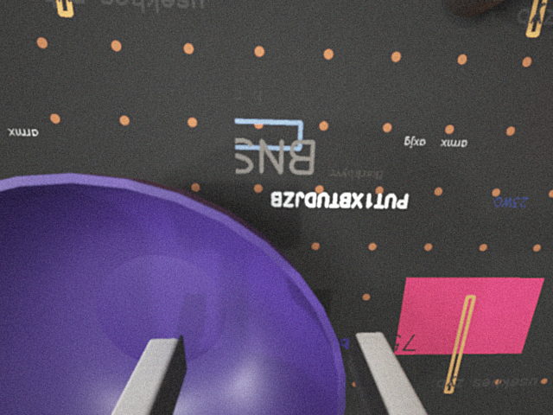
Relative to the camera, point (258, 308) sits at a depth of 6.6 in.
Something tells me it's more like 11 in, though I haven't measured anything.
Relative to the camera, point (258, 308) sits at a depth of 6.6 in.
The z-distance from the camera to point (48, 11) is 5.3 in.
